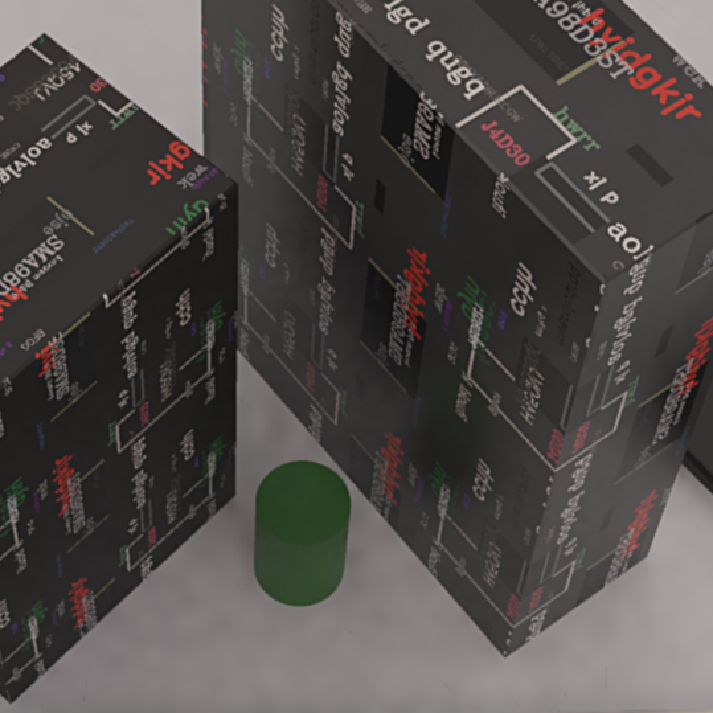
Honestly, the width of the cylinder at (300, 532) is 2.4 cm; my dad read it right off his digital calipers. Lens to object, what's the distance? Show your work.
Actual size ~ 2.4 cm (as stated)
Edges: (254, 531), (347, 535)
Size in pixels = sqrt((347 - 254)**2 + (535 - 531)**2) = 93 px
Focal length ~ 2270 px
Distance = focal length * actual size / size in pixels = 2270 * 2.4 / 93 = 58.6 cm
